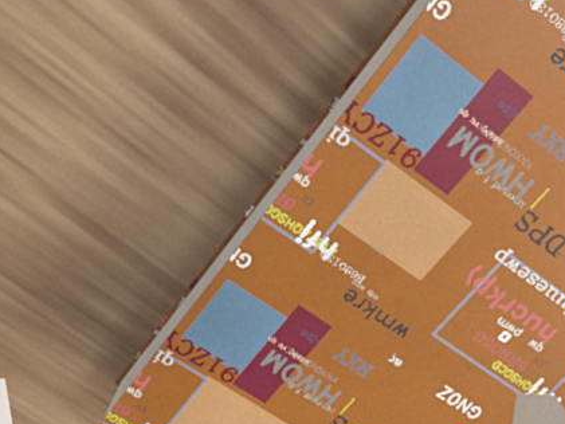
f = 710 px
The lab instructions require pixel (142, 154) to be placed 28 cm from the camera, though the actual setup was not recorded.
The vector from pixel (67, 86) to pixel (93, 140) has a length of 1.7 cm.
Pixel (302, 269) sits 19.1 cm from the camera.
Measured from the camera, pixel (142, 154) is 21.6 cm away.
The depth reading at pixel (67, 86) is 21 cm.
